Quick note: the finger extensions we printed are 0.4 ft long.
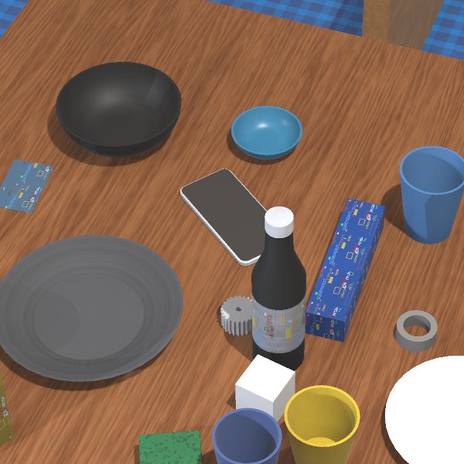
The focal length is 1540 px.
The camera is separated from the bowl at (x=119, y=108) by 6.7 ft.
